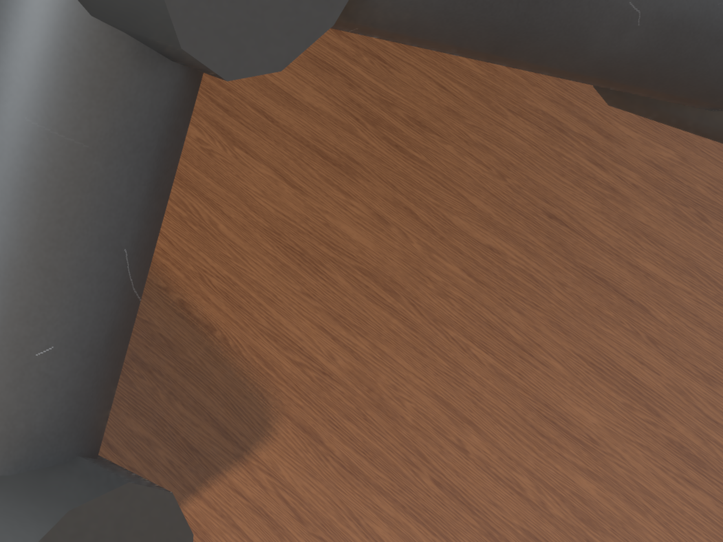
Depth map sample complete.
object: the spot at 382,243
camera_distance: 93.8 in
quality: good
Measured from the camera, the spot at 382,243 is 93.8 in away.
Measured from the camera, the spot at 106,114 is 13.8 in away.
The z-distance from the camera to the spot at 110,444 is 83.5 in.
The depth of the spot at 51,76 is 13.5 in.
